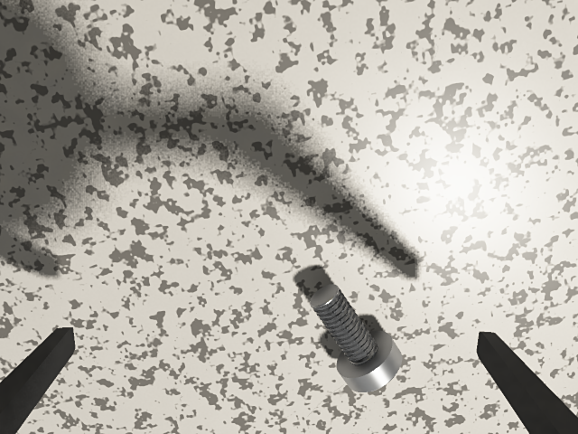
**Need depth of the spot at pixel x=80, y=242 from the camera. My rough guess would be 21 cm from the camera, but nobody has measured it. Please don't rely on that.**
15 cm

